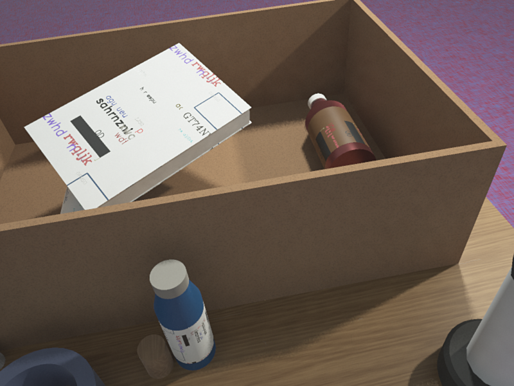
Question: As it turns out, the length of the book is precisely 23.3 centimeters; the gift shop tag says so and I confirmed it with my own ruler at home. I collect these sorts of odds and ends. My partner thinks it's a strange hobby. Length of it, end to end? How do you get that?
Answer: Real span = 23.3 cm (your figure)
No estimate is needed, so the answer is 23.3 cm.
